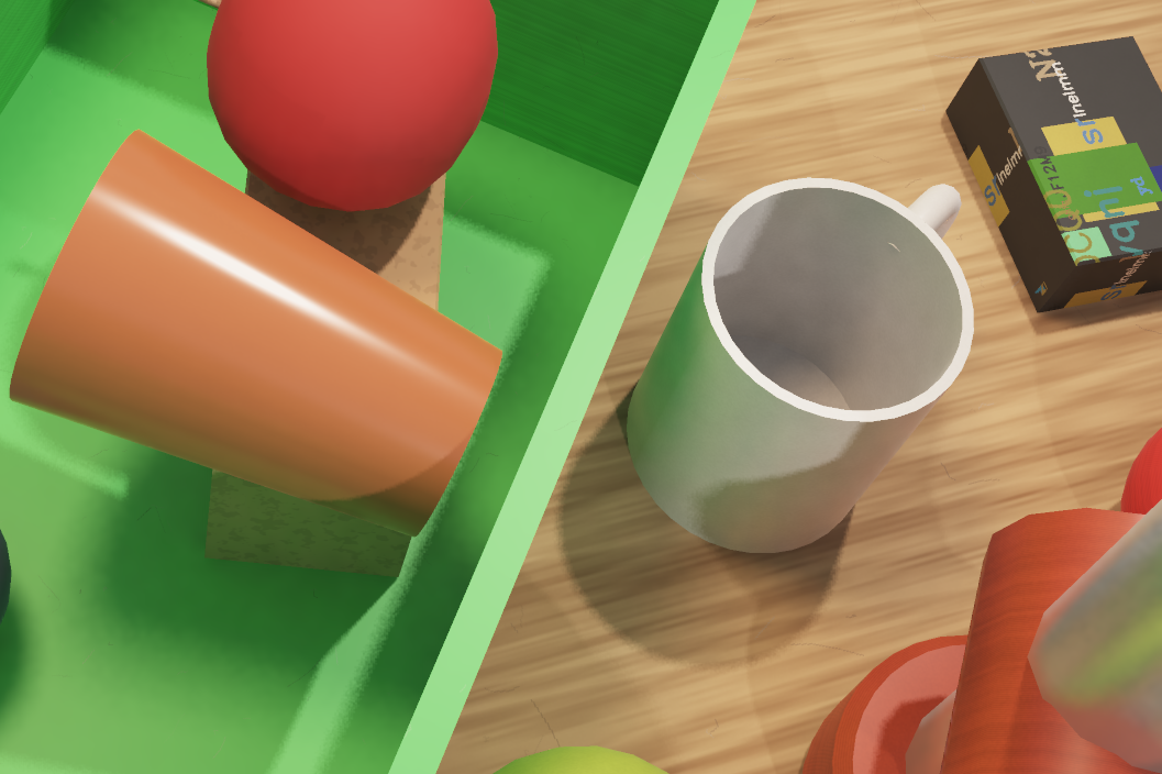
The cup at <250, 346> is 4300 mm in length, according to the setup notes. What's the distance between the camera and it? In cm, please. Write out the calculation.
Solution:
4300 mm can't be right, so I'll go by the picture.
Real span ≈ 9.7 cm
Edges: (58, 256), (459, 456)
Span in pixels = √((459 − 58)² + (456 − 256)²) = 448 px
Focal length ≈ 1940 px
Depth = focal length × real span / span in pixels = 1940 × 9.7 / 448 = 42.0 cm
